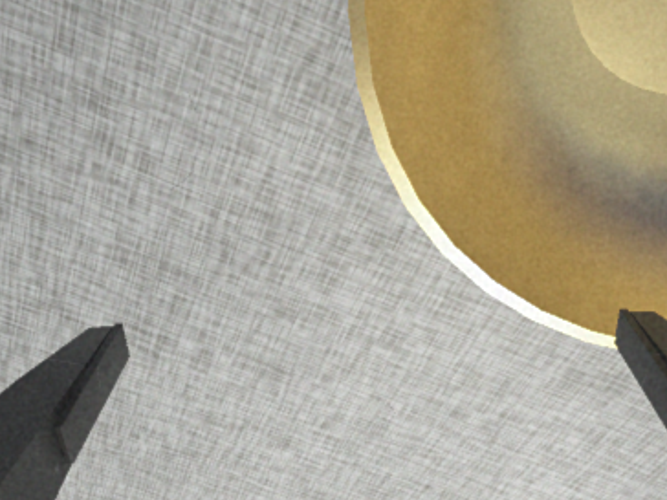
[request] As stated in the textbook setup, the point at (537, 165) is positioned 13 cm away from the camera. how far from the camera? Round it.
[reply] 13 cm
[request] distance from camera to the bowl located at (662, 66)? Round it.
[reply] 13 cm
